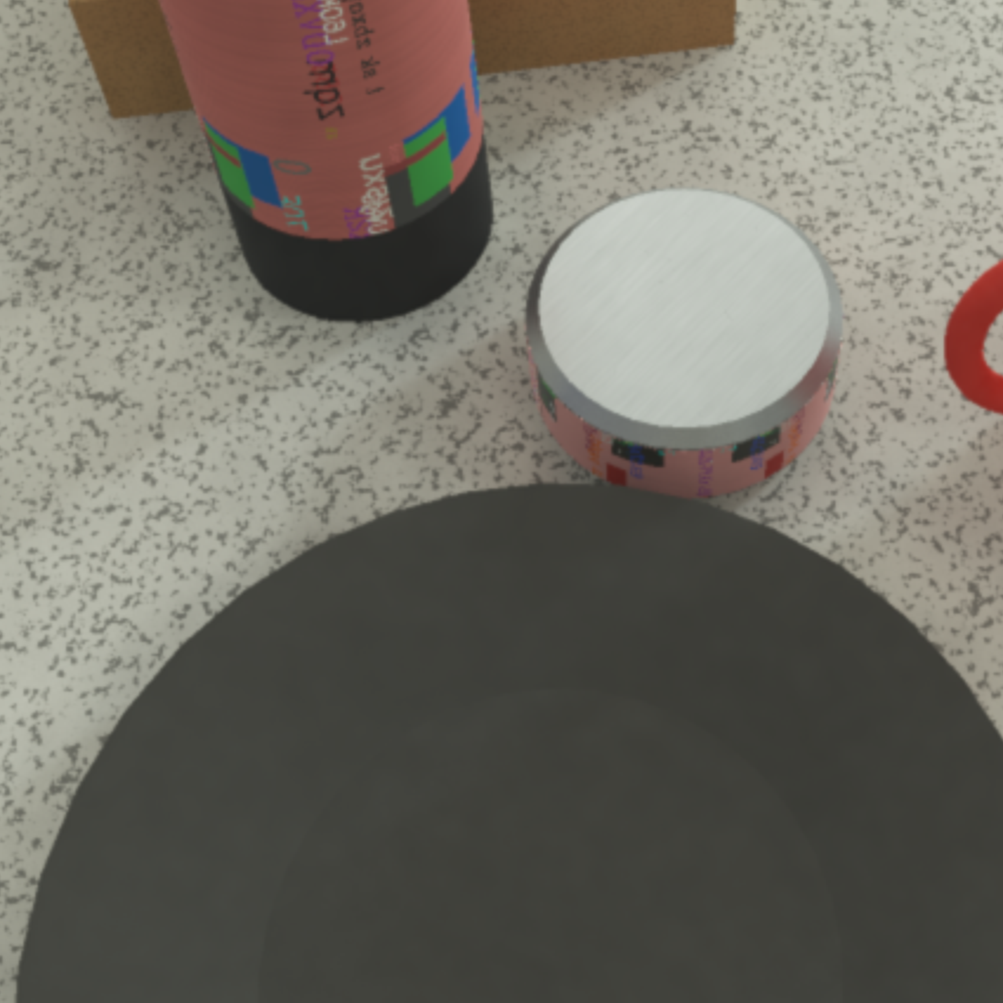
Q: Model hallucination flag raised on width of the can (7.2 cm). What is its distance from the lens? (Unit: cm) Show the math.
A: Physical span ≈ 8.3 cm
Edge pixels: (524, 314), (836, 366)
Apparent span = √((836 − 524)² + (366 − 314)²) = 316 px
Focal length ≈ 1770 px
Depth = focal length × physical span ÷ apparent span = 1770 × 8.3 ÷ 316 = 46.5 cm
